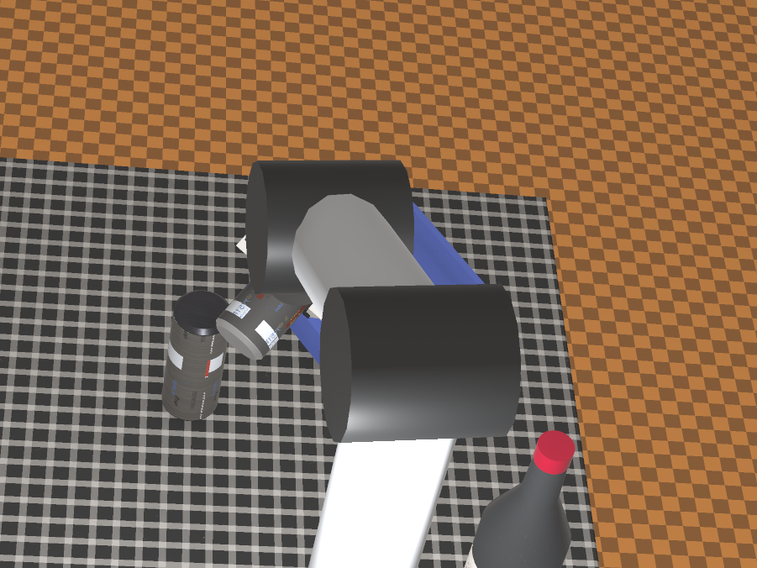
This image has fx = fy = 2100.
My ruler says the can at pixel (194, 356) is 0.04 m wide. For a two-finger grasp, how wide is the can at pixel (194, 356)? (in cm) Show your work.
Physical size = 4.0 cm, as given
Answer: 4.0 cm
